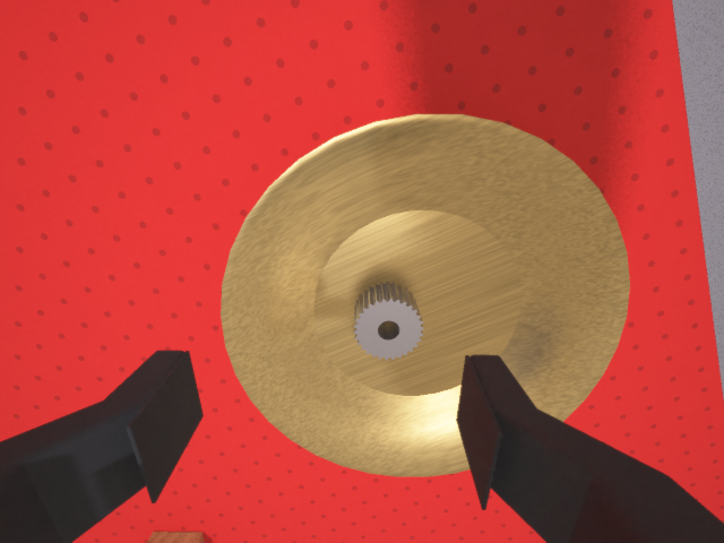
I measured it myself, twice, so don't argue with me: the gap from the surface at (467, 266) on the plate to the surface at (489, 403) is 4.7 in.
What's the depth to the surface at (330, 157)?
5.9 in.
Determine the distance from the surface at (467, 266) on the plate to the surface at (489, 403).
4.7 in.
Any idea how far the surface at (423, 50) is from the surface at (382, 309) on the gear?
4.6 in.
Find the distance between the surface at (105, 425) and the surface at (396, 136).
5.2 in.
